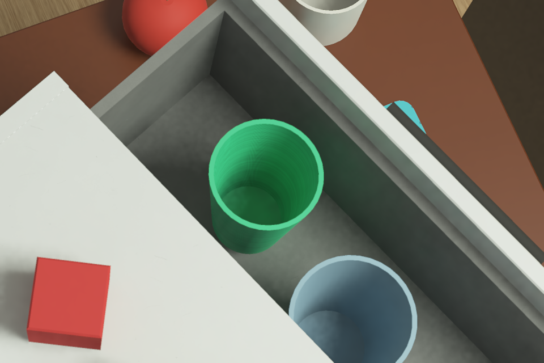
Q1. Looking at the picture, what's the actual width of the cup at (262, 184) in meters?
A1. 0.07

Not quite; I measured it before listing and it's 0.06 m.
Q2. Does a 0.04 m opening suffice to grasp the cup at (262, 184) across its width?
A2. no

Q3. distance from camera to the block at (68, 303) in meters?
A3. 0.7

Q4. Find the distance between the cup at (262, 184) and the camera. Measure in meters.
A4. 0.89

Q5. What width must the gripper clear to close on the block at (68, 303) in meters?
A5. 0.03

